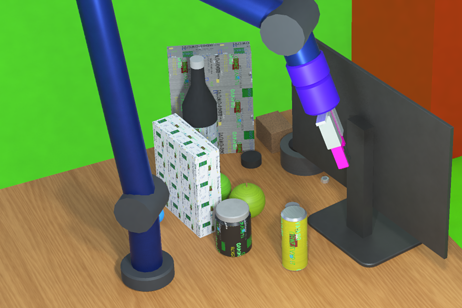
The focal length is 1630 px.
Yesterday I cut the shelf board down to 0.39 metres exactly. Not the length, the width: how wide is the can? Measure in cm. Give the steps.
Depth ≈ 330.3 cm
Opposite edges: (281, 238), (307, 238)
Size in the image = 307 - 281 = 26 px
Physical size = depth * size in the image / focal length = 330.3 * 26 / 1630 = 5.3 cm
